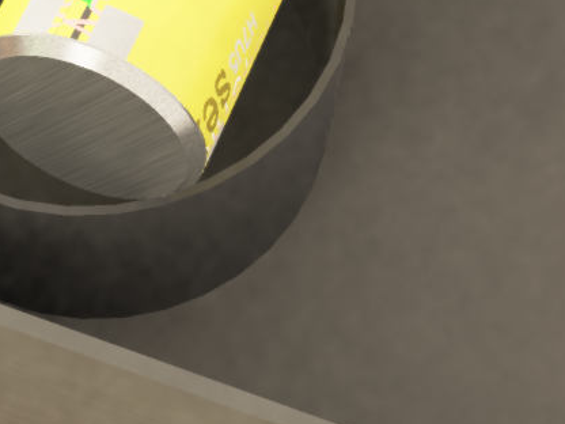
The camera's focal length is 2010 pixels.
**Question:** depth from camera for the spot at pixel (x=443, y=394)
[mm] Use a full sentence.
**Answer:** In camera coordinates, the spot at pixel (x=443, y=394) has a depth of 680 mm.

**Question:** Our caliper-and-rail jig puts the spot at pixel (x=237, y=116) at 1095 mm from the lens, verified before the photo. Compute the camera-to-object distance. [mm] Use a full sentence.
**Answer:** The spot at pixel (x=237, y=116) has a depth from the camera of 1095 mm.

